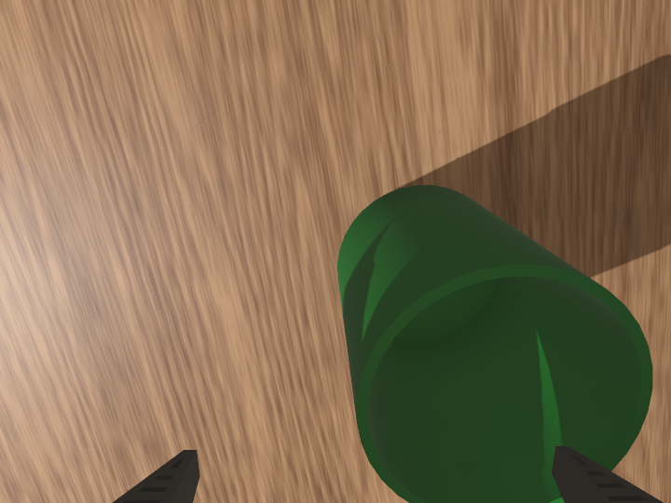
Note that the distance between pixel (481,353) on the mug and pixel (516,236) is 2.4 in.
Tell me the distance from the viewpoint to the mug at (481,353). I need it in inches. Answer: 6.3 in
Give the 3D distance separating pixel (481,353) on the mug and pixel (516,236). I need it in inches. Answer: 2.4 in
